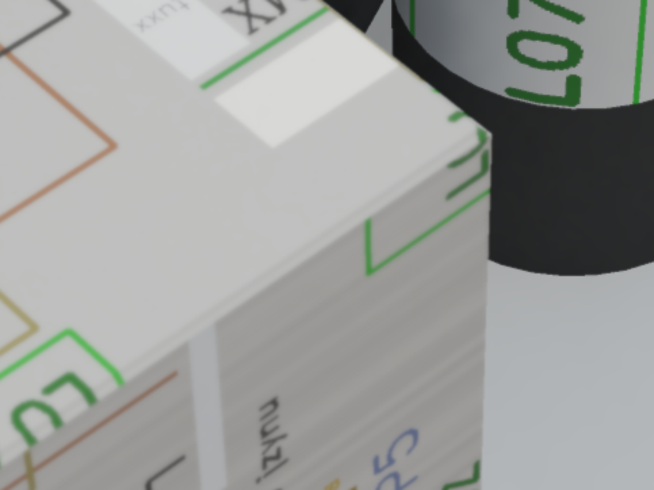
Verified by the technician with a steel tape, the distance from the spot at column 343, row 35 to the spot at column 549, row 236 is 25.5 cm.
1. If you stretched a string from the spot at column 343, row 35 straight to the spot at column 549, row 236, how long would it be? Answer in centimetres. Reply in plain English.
Straight line: 25.5 cm.
